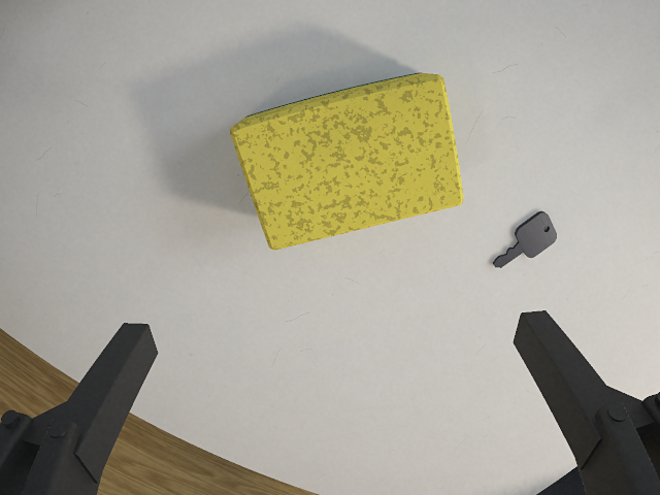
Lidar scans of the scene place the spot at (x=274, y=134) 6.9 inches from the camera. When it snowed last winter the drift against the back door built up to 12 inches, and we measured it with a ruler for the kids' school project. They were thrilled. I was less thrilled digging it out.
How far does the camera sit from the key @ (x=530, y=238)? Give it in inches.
9.5

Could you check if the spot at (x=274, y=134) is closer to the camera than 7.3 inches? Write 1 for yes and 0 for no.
1

